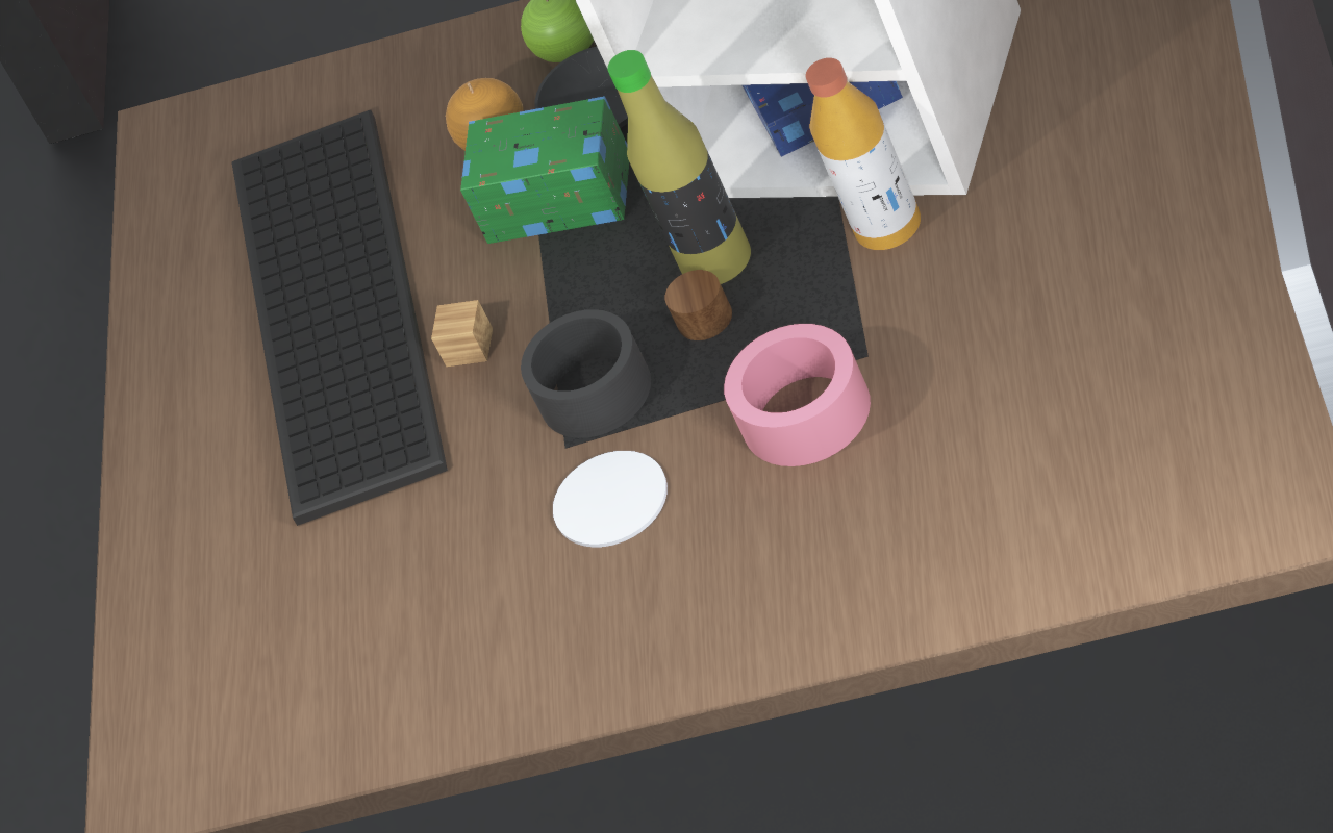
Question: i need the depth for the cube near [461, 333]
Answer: 3.8 meters

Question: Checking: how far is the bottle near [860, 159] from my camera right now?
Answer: 3.68 meters

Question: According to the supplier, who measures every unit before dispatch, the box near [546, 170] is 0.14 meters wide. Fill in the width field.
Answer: 0.14 meters

